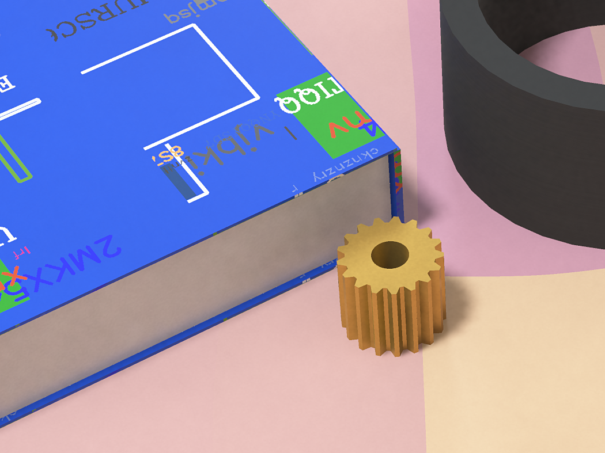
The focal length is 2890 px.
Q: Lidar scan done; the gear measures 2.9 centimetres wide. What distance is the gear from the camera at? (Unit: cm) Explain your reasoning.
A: Physical span ≈ 2.9 cm (from the question)
Edge pixels: (338, 290), (444, 283)
Span in the image = sqrt((444 - 338)^2 + (290 - 283)^2) = 106 px
Distance from the camera = focal length * physical span / span in the image = 2890 * 2.9 / 106 = 79.1 cm
